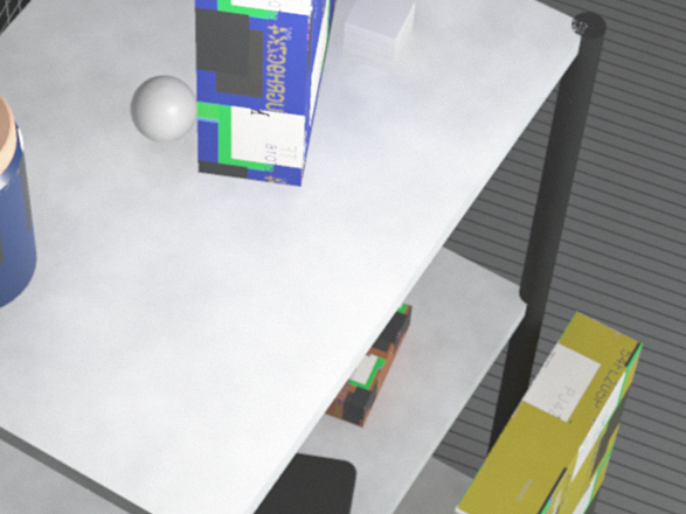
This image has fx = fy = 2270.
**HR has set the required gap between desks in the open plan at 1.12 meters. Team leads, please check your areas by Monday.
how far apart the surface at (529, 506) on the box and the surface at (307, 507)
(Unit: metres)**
0.16

